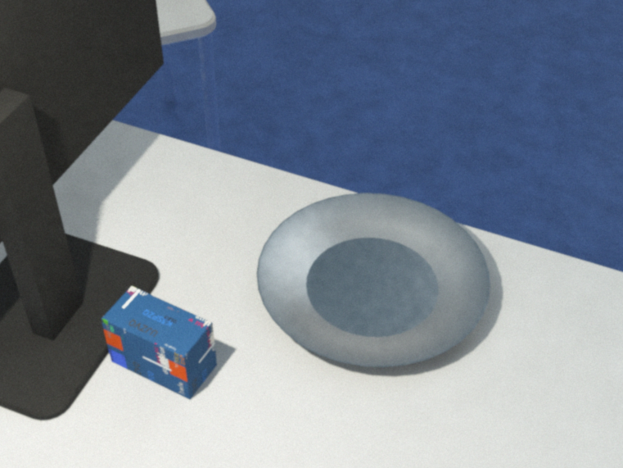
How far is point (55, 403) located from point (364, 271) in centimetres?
35.4
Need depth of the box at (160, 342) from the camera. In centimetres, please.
86.3
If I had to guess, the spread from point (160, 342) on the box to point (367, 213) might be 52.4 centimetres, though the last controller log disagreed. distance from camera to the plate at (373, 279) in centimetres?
100.9
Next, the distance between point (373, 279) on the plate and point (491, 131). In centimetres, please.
141.9
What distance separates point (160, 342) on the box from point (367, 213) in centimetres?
31.6
